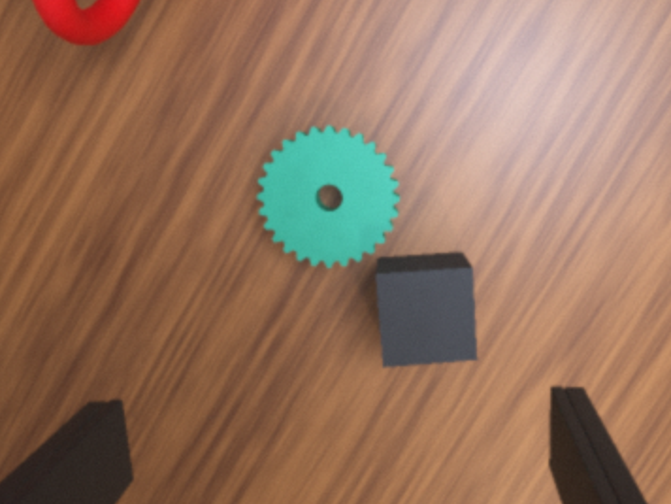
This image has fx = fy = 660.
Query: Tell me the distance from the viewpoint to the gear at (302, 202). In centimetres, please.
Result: 23.6 cm
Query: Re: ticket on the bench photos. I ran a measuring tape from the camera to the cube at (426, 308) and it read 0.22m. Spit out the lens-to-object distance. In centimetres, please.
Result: 22 cm
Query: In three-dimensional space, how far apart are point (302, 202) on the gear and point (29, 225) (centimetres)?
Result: 10 cm
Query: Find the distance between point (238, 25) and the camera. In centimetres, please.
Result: 24.2 cm
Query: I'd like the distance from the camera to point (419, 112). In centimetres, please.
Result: 24.1 cm
